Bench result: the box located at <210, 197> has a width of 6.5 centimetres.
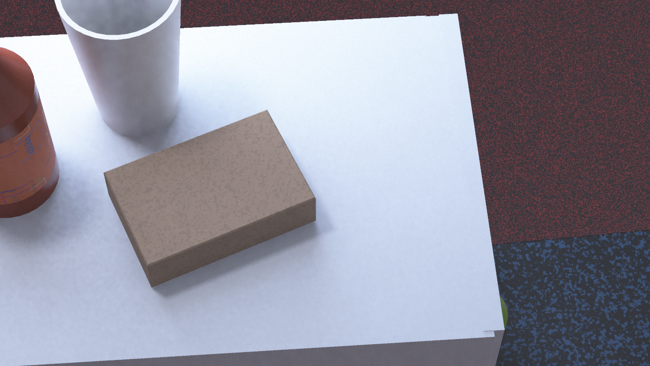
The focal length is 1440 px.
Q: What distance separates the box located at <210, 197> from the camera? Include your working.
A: Physical size ≈ 6.5 cm (from the question)
Opposite edges: (189, 140), (235, 253)
Size in the image = √((235 - 189)² + (253 - 140)²) = 122 px
Distance from the camera = focal length × physical size / size in the image = 1440 × 6.5 / 122 = 76.7 cm
